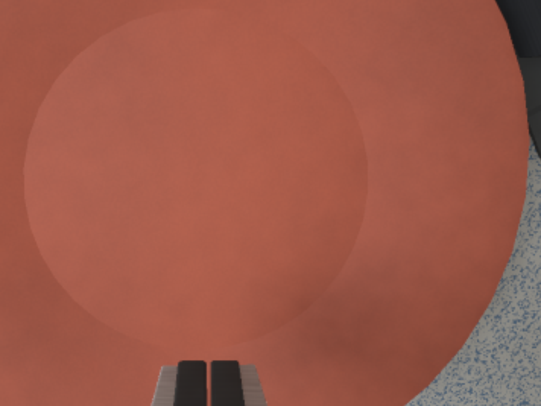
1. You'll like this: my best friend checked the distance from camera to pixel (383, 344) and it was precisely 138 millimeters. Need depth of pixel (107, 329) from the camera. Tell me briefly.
133 millimeters.
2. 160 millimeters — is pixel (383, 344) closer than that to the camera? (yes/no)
yes
